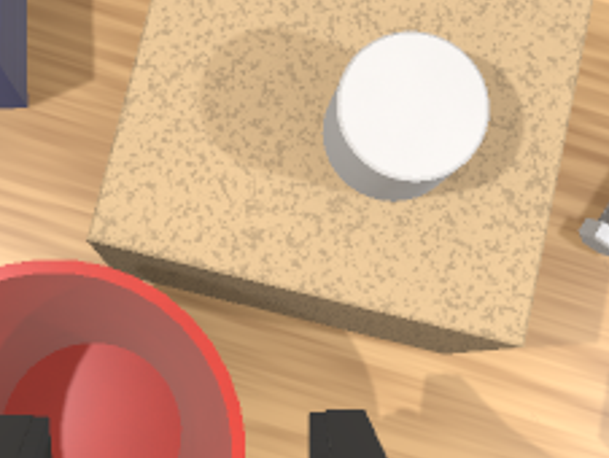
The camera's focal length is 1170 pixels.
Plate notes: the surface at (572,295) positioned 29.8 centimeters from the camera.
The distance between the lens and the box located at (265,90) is 22.2 centimeters.
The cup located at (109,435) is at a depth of 28.1 centimeters.
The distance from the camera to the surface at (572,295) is 29.8 centimeters.
